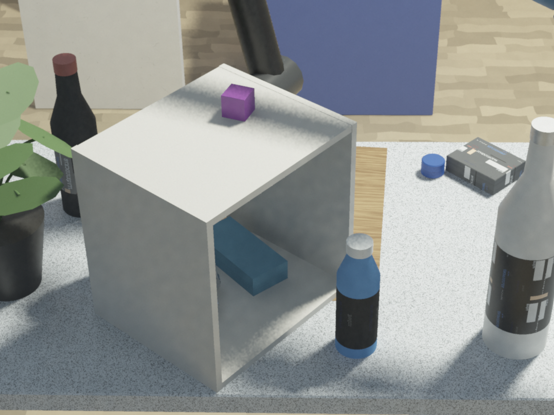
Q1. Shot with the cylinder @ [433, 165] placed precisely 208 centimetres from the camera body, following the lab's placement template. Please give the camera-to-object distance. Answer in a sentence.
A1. The camera sees the cylinder @ [433, 165] at a depth of 208 centimetres.

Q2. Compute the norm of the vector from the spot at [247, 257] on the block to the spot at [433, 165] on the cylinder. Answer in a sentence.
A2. The straight-line distance between the spot at [247, 257] on the block and the spot at [433, 165] on the cylinder is 43 centimetres.

